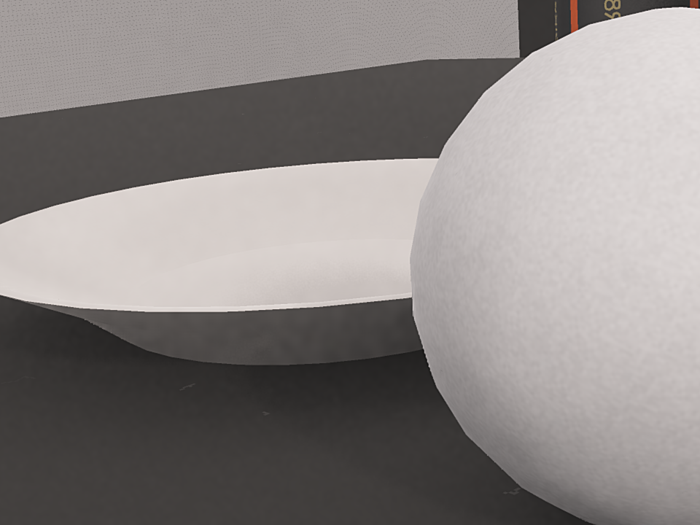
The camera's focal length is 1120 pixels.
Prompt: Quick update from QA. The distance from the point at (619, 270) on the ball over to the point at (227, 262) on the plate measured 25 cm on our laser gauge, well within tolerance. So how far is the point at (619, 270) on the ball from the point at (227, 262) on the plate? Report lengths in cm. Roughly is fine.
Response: 25 cm

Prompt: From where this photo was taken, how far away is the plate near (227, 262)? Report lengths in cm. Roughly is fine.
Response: 38 cm

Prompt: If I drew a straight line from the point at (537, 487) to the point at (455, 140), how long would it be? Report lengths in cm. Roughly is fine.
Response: 6 cm

